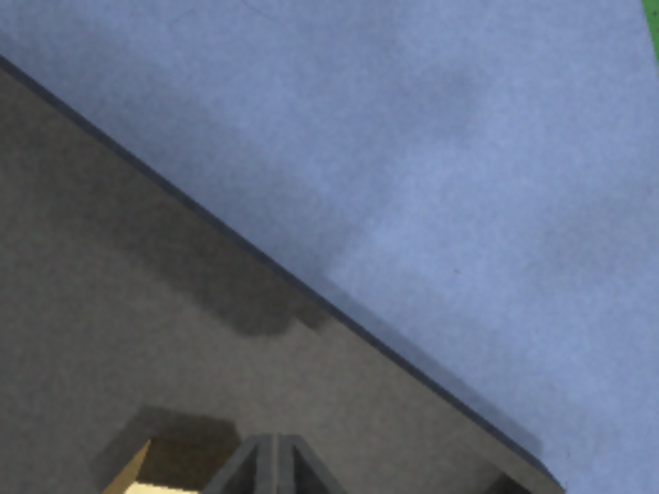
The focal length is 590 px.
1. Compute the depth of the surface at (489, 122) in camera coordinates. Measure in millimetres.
About 138 mm
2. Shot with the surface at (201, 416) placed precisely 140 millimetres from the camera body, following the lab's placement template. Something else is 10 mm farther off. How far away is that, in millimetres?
150 mm
